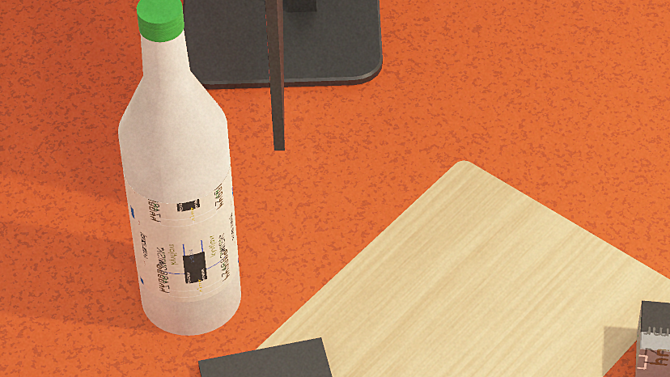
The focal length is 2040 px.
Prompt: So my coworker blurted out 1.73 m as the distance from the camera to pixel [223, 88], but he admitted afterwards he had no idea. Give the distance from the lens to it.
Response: 1.71 m

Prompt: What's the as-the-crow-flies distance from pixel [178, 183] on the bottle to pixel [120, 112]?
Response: 0.3 m

